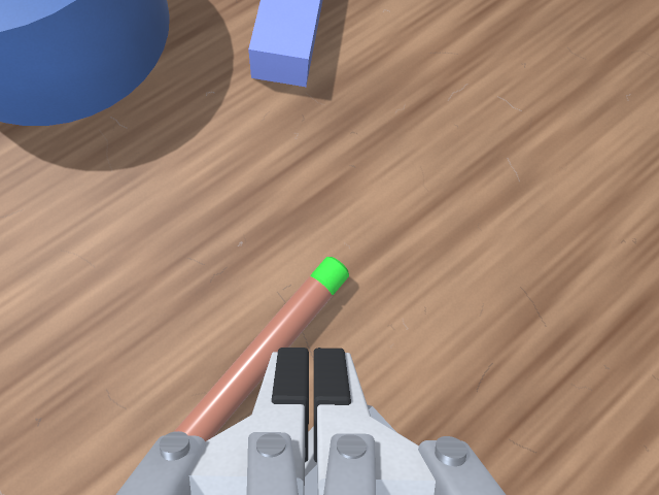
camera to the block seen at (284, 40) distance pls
Approximately 17.3cm.
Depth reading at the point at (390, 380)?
Approximately 15.6cm.
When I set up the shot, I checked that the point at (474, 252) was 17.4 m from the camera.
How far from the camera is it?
17.4 m can't be right. It looks like about 17.4cm.
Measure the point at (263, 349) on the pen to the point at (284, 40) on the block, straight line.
Somewhere around 11.7cm.
